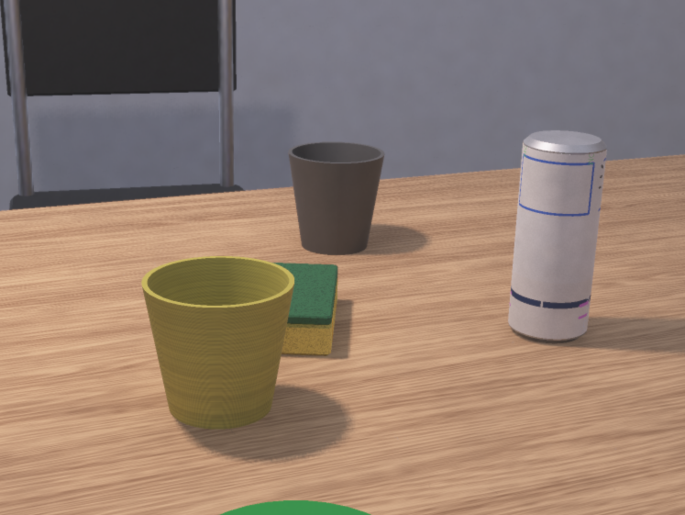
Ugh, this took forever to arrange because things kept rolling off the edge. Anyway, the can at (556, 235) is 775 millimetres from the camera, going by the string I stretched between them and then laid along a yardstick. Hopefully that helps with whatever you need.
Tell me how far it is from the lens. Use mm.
775 millimetres.

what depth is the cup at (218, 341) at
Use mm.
Approx. 631 millimetres.

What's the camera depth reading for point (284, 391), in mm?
Approx. 715 millimetres.

